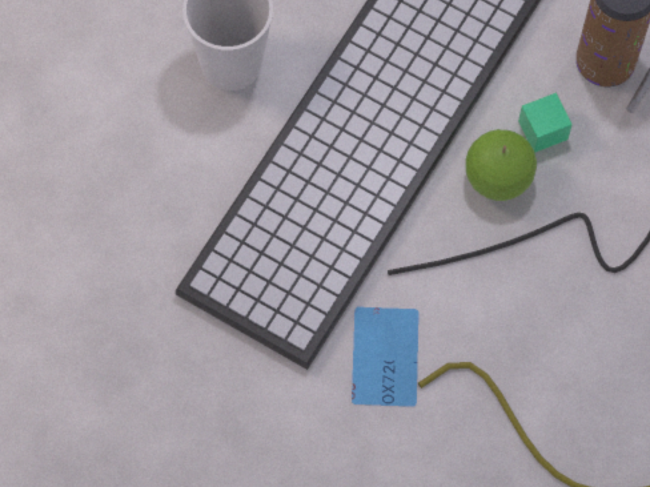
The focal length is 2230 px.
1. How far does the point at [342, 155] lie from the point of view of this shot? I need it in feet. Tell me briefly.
Around 6.3 ft.
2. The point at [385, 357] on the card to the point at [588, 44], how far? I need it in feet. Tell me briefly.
~1 ft
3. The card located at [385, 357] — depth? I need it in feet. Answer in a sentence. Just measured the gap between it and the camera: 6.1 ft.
You said it's 6.1 ft.
